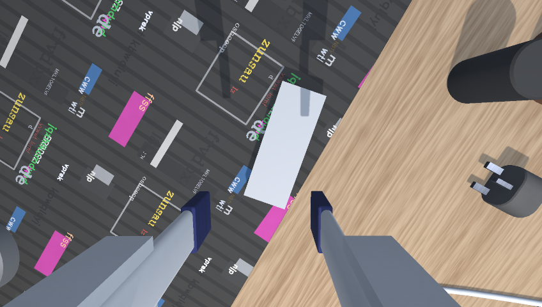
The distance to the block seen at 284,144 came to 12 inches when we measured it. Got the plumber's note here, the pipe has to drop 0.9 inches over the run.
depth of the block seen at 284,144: 12 inches.
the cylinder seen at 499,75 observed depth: 9.3 inches.
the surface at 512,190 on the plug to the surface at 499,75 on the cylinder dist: 5.4 inches.
